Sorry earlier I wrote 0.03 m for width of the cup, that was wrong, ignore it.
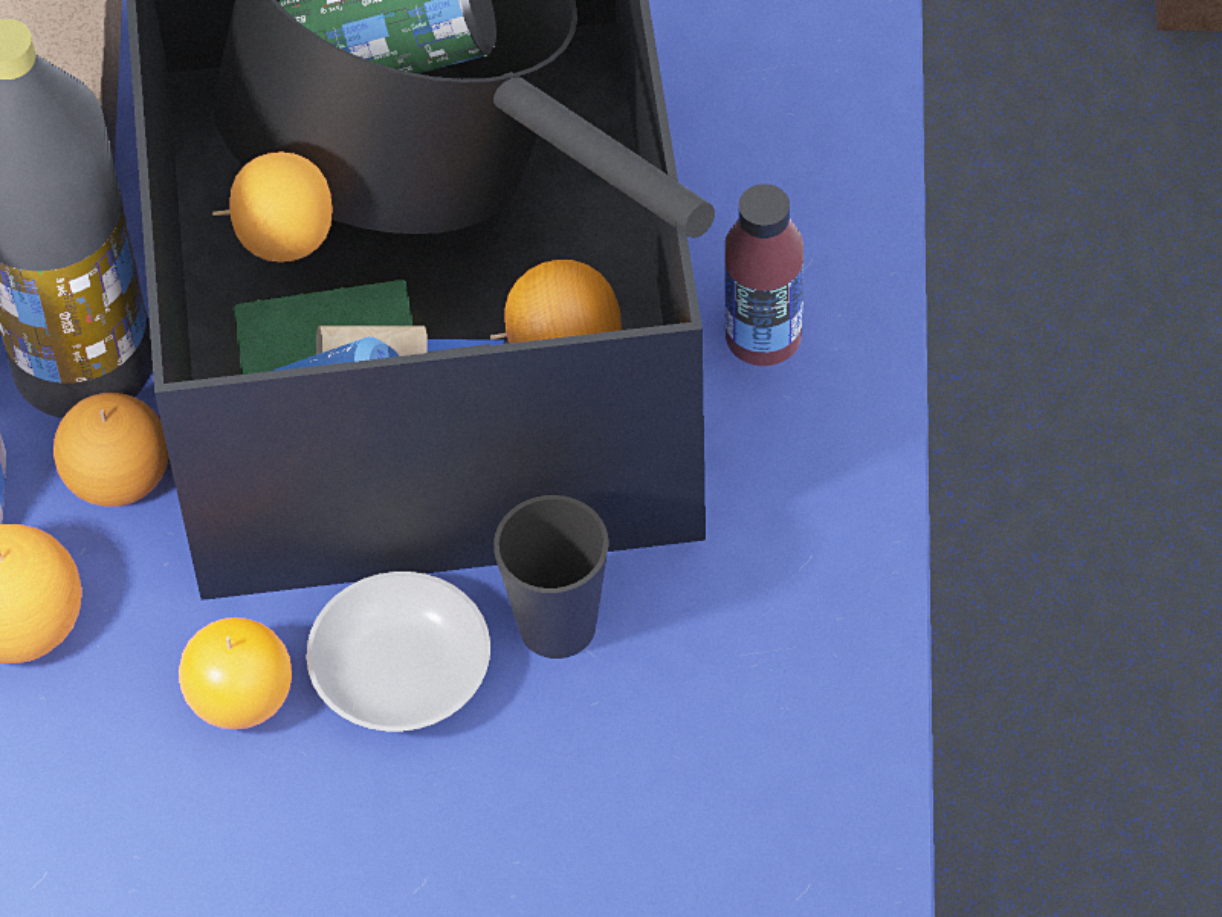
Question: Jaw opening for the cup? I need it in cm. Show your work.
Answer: Distance from the camera ≈ 226.4 cm
Opposite edges: (501, 576), (602, 576)
Size in the image = 602 - 501 = 101 px
Focal length ≈ 4020 px
Physical size = distance from the camera * size in the image / focal length = 226.4 * 101 / 4020 = 5.7 cm
